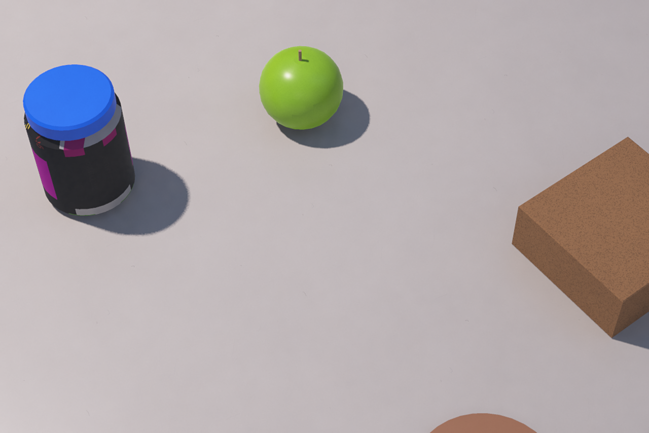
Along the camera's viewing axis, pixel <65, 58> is 1069 millimeters out.
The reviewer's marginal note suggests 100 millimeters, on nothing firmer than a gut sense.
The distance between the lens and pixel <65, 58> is 1069 millimeters.
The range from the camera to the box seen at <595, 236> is 886 millimeters.
